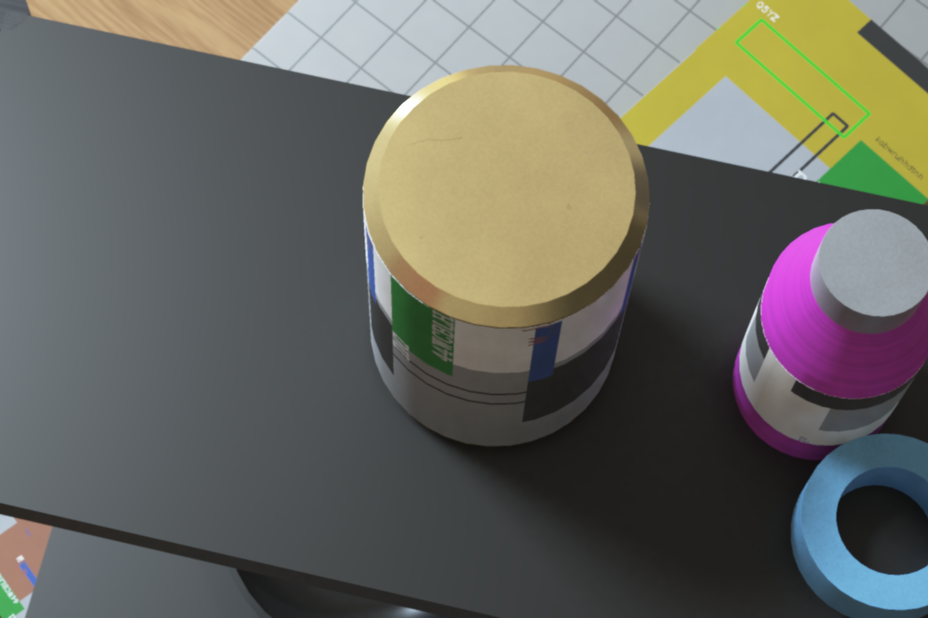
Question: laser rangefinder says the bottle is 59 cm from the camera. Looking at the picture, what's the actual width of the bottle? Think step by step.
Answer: Depth = 59.0 cm (as stated)
Edges: (765, 287), (913, 378)
Size in pixels = √((913 − 765)² + (378 − 287)²) = 174 px
Focal length ≈ 2190 px
True size = depth × size in pixels / focal length = 59.0 × 174 / 2190 = 4.7 cm
